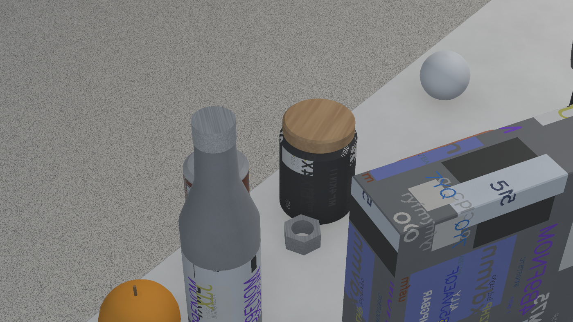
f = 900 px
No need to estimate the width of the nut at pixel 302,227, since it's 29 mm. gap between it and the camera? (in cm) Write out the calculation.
True size ≈ 2.9 cm, as given
Edge pixels: (284, 234), (320, 234)
Size in pixels = 320 - 284 = 36 px
Distance = focal length · true size / size in pixels = 900 · 2.9 / 36 = 72.5 cm
